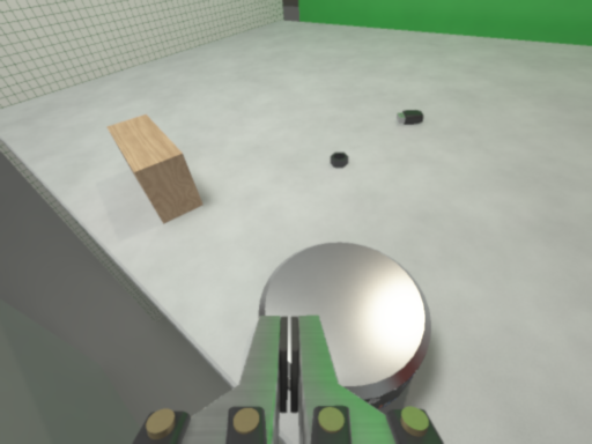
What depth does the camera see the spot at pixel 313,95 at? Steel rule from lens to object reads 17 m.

17 m can't be right. It looks like about 17 in.

